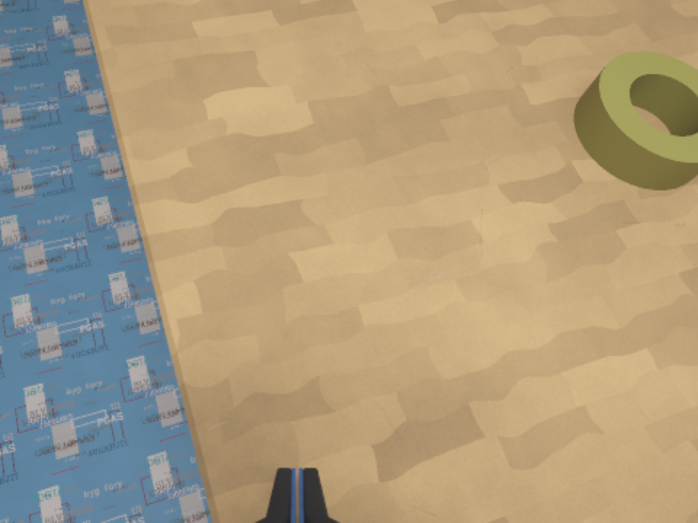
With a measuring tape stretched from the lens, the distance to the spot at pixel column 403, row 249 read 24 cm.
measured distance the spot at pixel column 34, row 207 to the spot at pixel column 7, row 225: 6.6 cm
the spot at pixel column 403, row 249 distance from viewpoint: 24 cm
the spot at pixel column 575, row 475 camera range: 21.2 cm
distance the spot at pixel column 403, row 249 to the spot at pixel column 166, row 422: 95.2 cm
